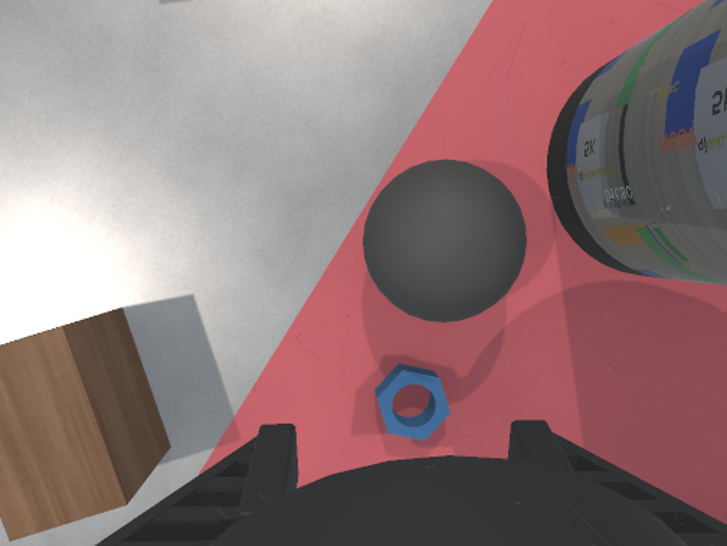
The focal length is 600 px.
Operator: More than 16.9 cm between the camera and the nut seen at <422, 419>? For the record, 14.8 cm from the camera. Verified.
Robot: Nope.
